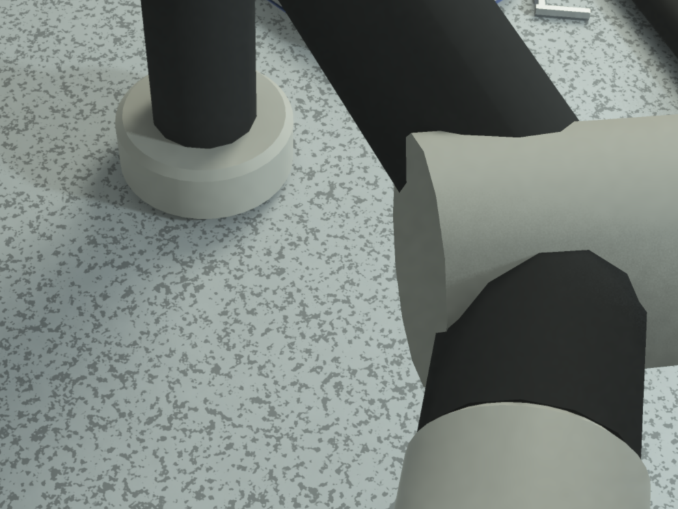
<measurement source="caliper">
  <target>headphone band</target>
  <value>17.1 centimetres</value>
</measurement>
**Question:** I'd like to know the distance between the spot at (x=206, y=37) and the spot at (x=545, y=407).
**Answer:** Roughly 32.9 centimetres.

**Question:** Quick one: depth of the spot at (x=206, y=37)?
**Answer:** Roughly 53.7 centimetres.

